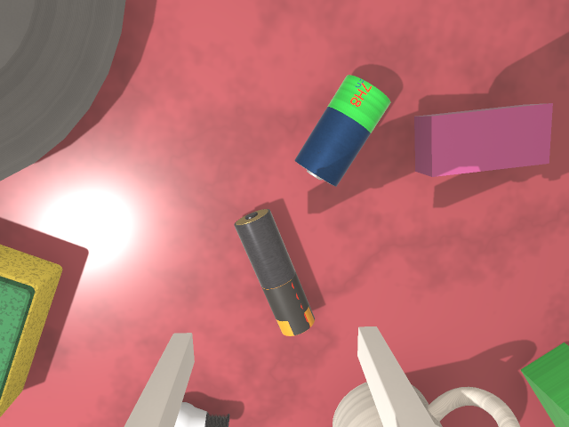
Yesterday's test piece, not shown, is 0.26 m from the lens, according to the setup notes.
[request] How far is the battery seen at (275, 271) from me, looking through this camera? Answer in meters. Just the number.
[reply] 0.208
